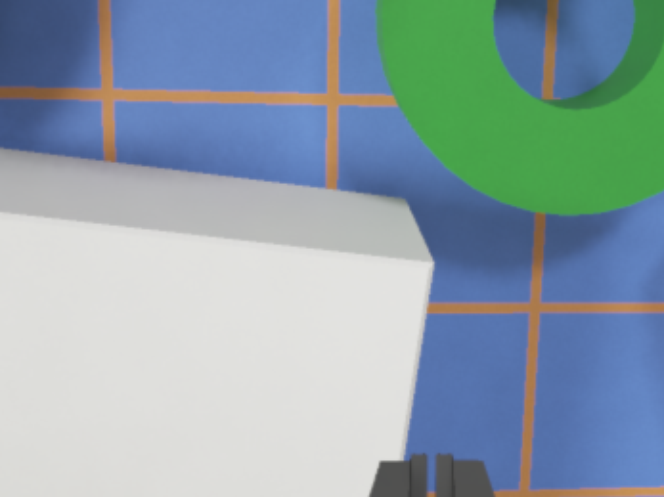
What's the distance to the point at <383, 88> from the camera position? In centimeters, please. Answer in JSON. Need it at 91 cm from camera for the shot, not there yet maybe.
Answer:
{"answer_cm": 19.1}
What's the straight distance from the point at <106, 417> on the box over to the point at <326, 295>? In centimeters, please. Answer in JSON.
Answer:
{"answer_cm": 3.8}
